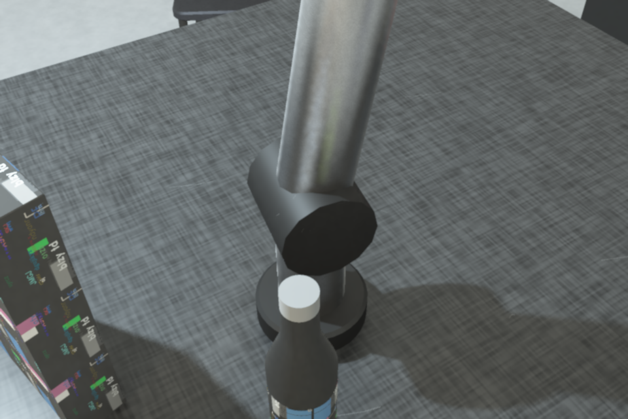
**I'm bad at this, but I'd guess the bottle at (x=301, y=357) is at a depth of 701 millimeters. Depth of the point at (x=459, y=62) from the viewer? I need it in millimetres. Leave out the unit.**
1112

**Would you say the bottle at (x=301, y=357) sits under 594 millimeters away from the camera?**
Yep.

